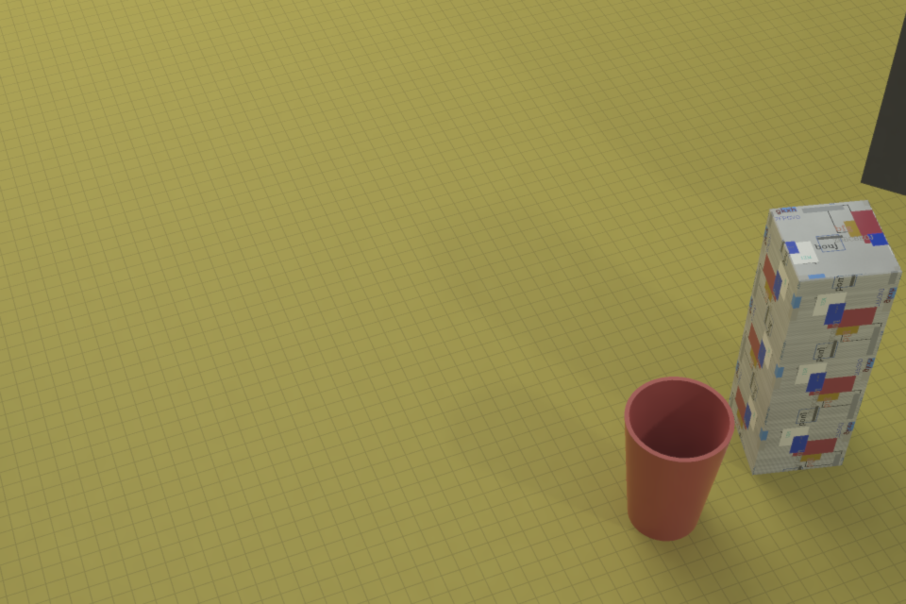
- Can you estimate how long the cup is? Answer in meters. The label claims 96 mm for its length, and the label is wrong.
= 0.113
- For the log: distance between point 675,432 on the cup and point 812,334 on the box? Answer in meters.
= 0.119
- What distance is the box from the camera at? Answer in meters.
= 0.925
